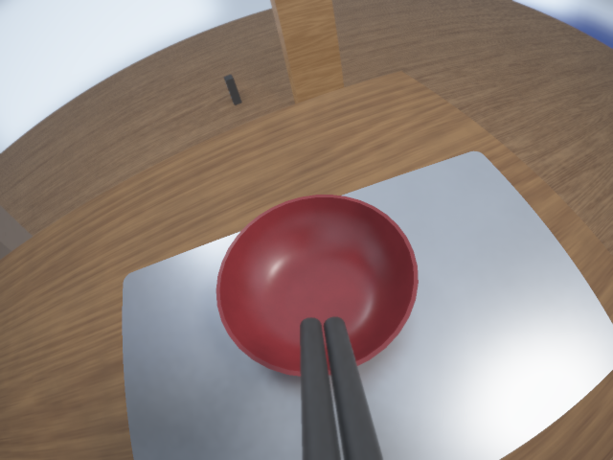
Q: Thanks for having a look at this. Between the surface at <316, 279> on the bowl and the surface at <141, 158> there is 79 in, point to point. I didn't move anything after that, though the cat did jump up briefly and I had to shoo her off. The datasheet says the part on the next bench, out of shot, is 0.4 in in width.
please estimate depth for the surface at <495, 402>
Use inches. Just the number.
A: 6.8
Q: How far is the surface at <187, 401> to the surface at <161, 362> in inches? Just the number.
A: 1.7
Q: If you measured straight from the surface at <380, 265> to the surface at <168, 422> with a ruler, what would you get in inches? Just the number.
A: 8.4
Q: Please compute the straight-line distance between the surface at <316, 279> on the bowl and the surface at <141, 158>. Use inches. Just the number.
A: 79
